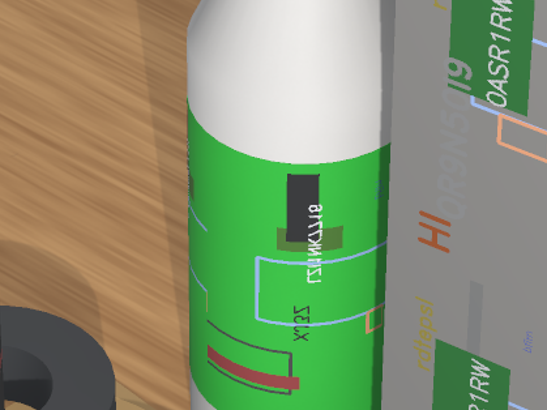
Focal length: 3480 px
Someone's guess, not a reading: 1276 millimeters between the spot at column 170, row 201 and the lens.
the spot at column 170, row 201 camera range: 981 millimeters.
